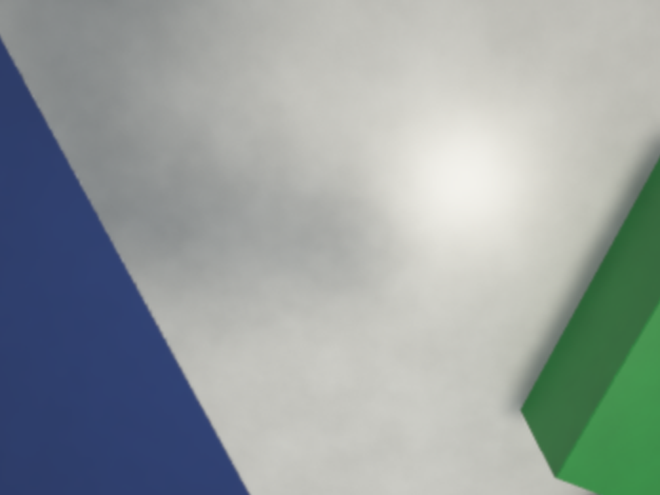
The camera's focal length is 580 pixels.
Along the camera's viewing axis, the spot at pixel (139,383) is 1252 millimetres out.
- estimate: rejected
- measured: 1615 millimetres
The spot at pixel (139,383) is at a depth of 1615 millimetres.
